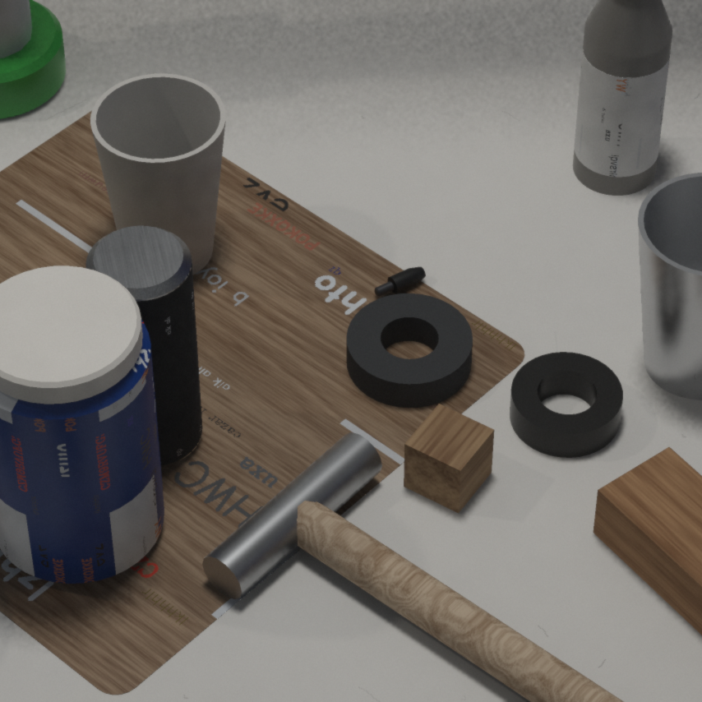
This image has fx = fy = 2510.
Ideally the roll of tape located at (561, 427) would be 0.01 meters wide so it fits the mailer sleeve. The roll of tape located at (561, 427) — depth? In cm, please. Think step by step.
Real size ~ 5.9 cm
Opposite edges: (511, 398), (621, 410)
Size in the image = sqrt((621 - 511)**2 + (410 - 398)**2) = 111 px
Depth = focal length * real size / size in the image = 2510 * 5.9 / 111 = 133.4 cm
